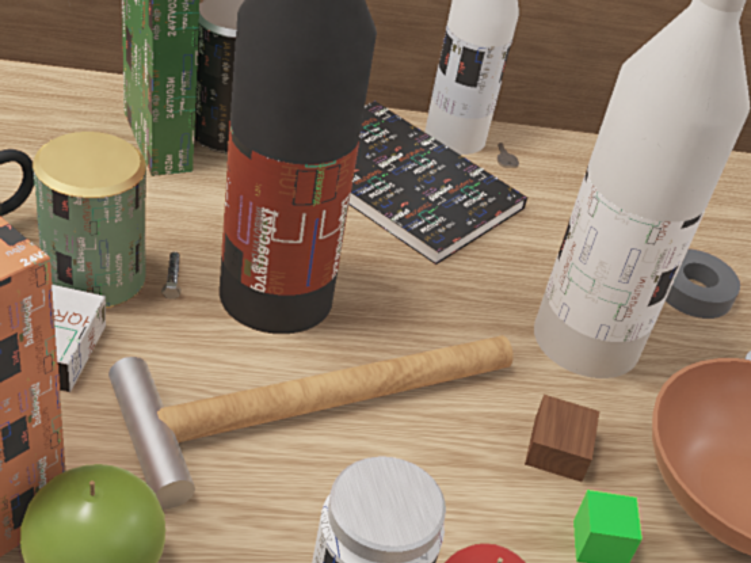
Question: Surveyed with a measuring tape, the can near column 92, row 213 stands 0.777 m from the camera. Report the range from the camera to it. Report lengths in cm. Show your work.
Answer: Depth ~ 77.7 cm (from the question)
No estimate is needed, so the answer is 77.7 cm.
